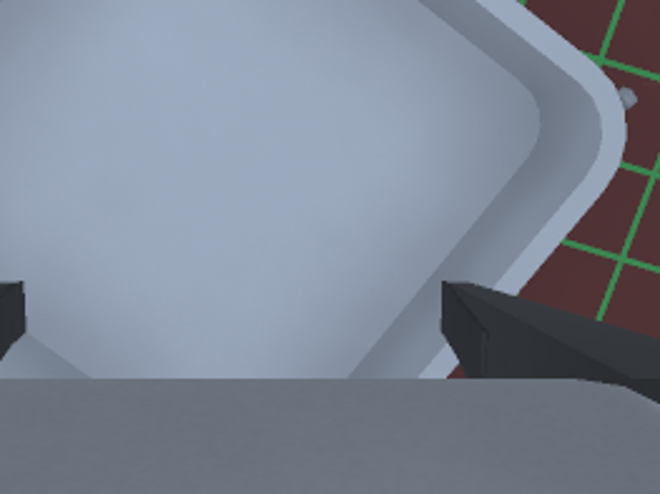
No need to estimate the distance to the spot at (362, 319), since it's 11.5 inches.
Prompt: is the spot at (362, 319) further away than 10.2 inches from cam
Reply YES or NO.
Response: YES

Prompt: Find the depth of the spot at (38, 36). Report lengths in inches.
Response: 10 inches

